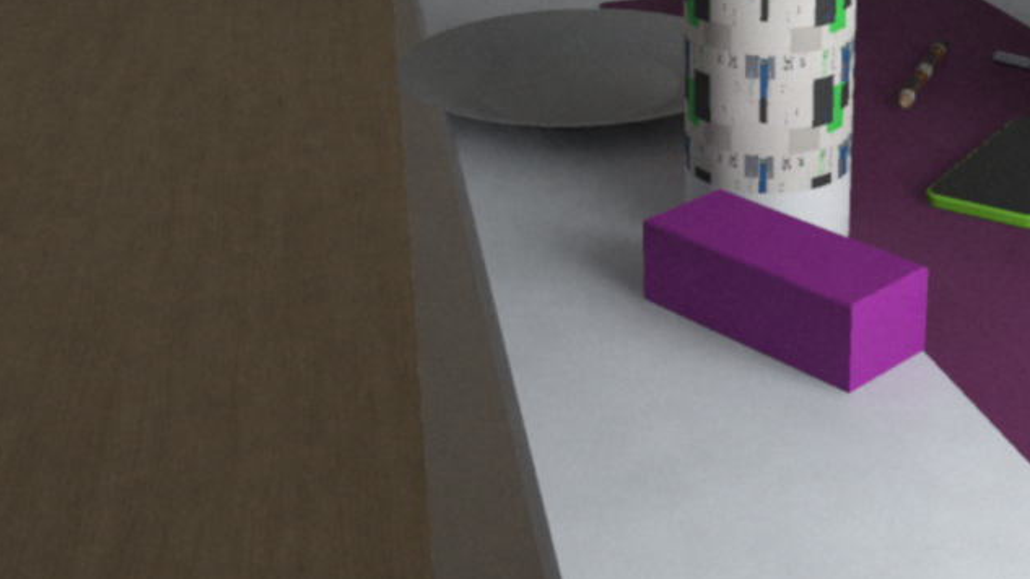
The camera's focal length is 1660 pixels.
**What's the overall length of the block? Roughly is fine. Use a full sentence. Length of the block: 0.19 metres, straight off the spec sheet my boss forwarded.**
The true length of the block, not its pixel size, is 0.19 metres.

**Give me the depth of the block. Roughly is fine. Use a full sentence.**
The distance between the lens and the block is 0.98 metres.

